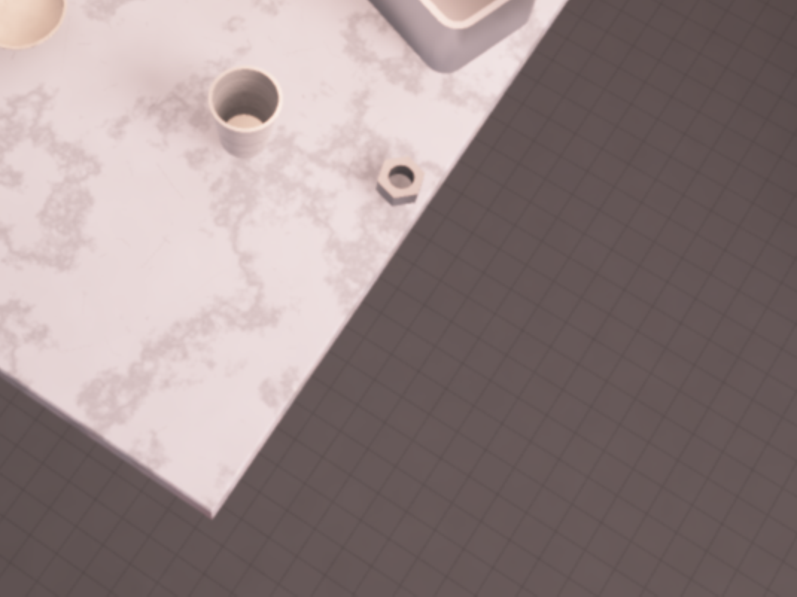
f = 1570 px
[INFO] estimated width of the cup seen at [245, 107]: 0.06 metres
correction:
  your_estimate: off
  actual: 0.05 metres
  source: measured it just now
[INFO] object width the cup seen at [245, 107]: 0.05 metres
